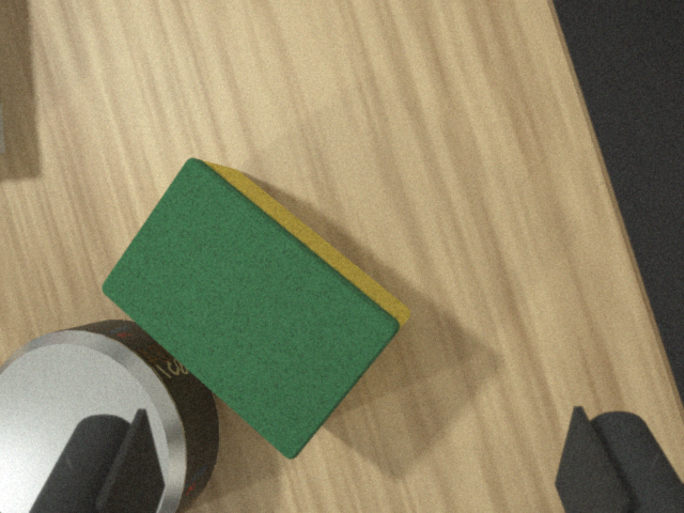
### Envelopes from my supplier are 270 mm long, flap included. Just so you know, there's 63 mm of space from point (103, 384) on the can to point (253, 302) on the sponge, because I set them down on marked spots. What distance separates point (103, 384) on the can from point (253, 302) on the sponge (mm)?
63 mm

